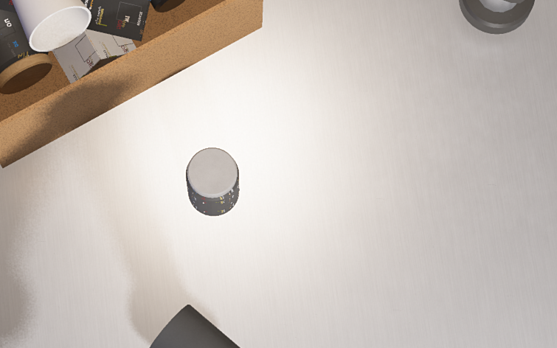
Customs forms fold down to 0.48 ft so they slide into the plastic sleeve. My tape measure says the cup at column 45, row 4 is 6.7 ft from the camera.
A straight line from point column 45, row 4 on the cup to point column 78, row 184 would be 0.9 ft long.
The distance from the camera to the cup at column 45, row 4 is 6.7 ft.
